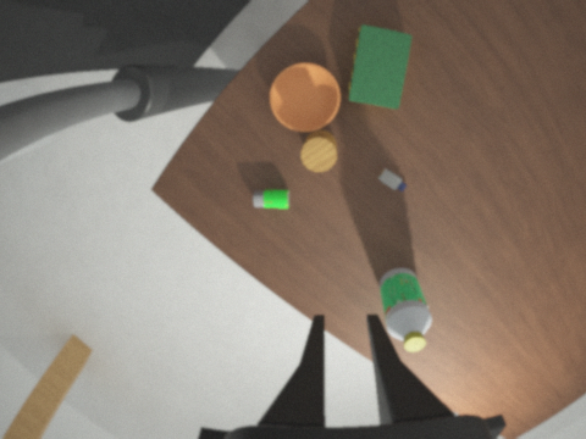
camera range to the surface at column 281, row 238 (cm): 50.3
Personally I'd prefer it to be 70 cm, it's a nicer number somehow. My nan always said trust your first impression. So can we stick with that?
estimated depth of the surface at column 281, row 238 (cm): 50.3
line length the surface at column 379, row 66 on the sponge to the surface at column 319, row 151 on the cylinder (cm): 13.2
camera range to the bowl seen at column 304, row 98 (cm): 40.3
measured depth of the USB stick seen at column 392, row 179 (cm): 43
